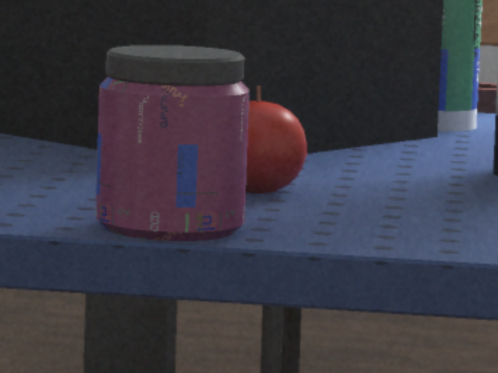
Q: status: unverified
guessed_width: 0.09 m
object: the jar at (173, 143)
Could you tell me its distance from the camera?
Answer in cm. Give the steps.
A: Actual size: about 8.0 cm
Edge pixels: (98, 140), (246, 145)
Apparent size = sqrt((246 - 98)^2 + (145 - 140)^2) = 148 px
Focal length: about 2410 px
Depth = focal length * actual size / apparent size = 2410 * 8.0 / 148 = 130.3 cm
